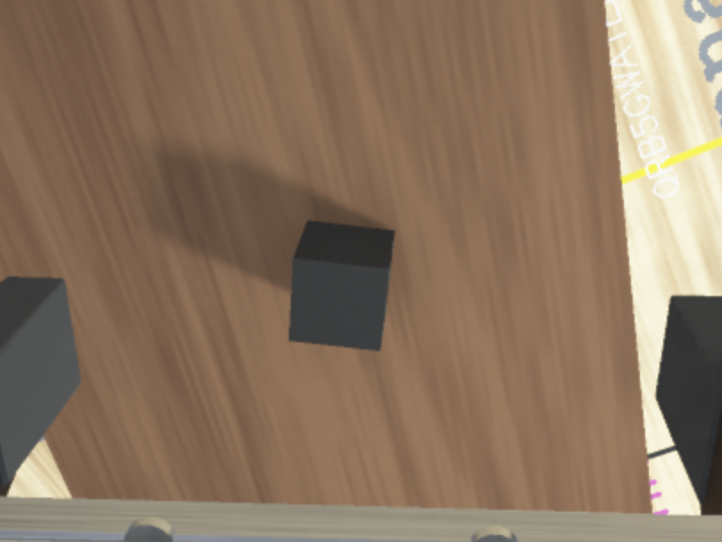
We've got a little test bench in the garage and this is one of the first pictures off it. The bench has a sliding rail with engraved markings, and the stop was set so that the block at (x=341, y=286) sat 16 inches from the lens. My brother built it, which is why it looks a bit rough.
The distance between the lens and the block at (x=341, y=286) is 16 inches.
